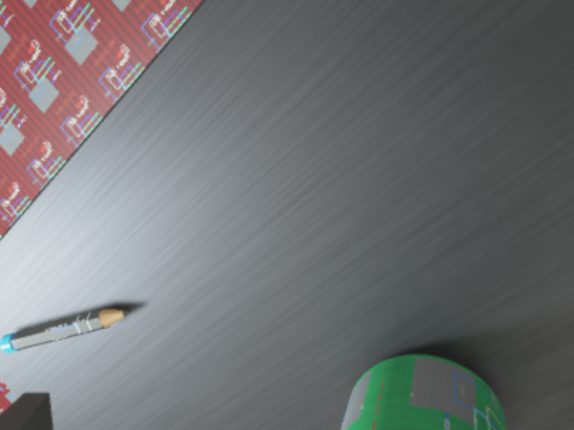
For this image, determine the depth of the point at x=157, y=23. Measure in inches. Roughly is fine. 45
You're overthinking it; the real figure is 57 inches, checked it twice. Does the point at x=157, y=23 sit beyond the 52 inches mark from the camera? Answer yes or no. yes
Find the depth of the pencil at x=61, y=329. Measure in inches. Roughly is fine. 13
